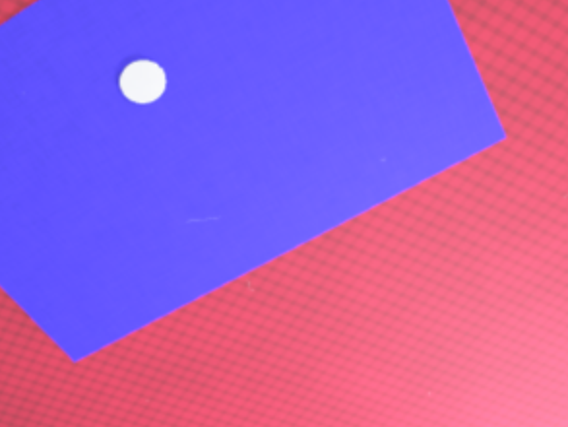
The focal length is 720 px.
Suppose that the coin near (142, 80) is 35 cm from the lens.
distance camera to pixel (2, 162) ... 36 cm
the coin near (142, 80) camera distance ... 35 cm
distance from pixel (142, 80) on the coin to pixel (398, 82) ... 13 cm
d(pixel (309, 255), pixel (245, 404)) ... 13 cm
